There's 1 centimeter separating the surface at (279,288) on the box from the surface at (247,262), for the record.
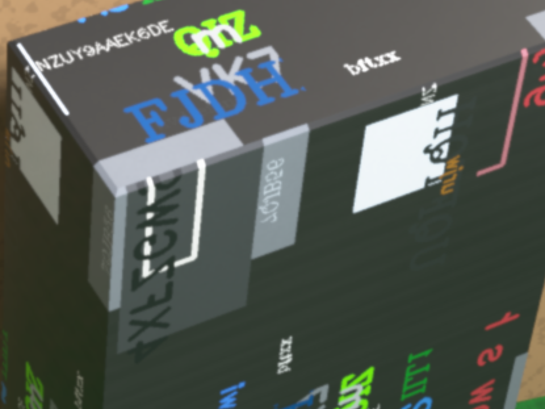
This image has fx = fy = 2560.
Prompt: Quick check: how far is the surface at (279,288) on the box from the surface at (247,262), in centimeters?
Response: 1 centimeter

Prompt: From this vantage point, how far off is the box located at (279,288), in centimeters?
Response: 35.6 centimeters

